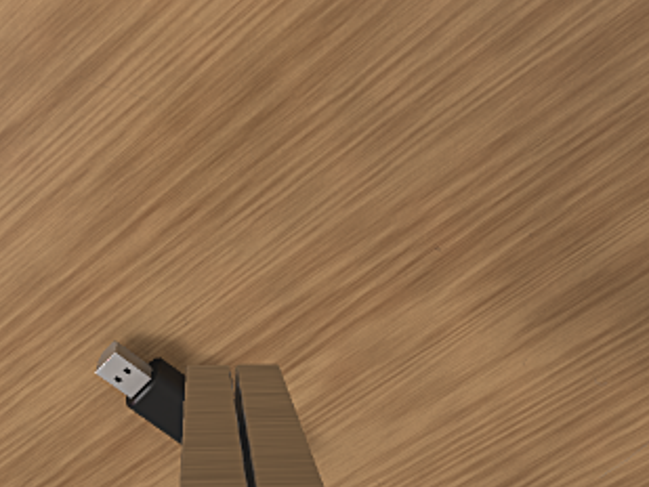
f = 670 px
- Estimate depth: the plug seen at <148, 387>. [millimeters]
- Approximately 164 mm.
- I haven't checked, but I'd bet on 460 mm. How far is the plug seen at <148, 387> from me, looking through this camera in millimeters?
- Approximately 164 mm.
